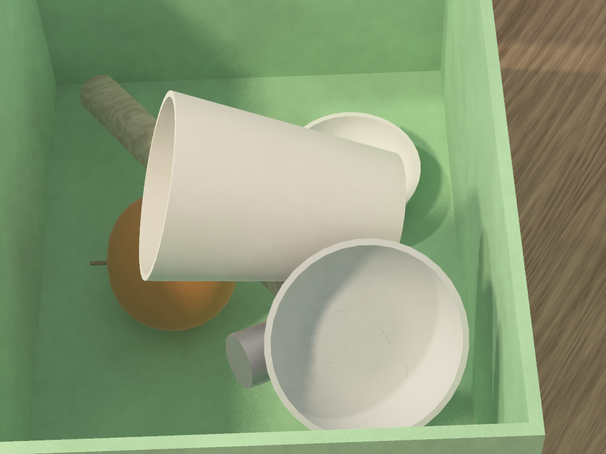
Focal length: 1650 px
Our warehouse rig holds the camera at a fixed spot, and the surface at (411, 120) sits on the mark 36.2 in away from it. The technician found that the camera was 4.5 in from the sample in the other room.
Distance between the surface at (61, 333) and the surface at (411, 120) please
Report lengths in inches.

9 in.

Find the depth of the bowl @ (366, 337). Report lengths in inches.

26.9 in.

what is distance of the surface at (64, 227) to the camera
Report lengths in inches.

34.8 in.

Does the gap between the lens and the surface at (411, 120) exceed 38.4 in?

No.

